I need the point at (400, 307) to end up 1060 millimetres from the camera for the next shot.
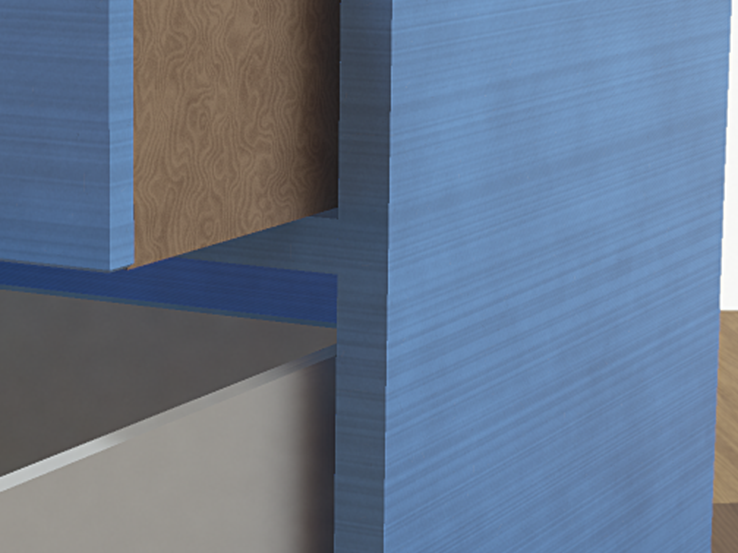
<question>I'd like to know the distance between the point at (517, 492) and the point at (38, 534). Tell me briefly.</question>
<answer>~259 millimetres</answer>
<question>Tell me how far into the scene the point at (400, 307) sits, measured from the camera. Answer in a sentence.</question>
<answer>I'd estimate 783 millimetres.</answer>
